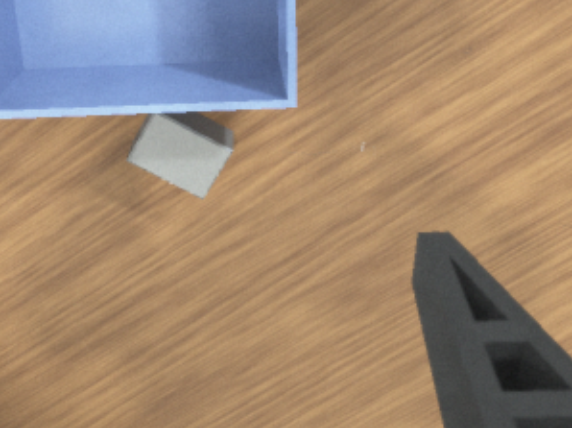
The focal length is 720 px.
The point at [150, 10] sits 22 centimetres from the camera.
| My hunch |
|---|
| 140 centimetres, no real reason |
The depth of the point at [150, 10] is 22 centimetres.
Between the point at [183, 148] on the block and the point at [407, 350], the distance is 13 centimetres.
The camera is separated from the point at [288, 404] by 30 centimetres.
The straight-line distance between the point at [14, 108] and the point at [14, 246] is 8 centimetres.
